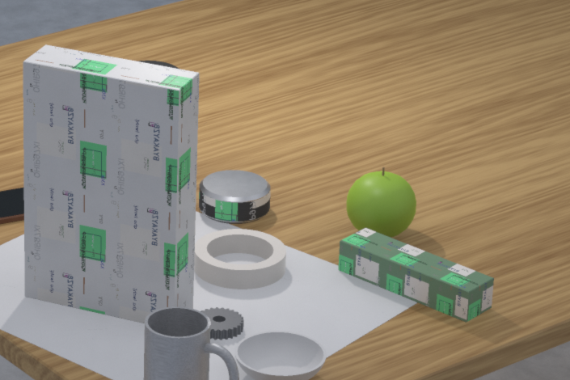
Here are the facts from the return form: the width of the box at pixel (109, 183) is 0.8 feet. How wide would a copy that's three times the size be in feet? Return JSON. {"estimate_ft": 2.4}
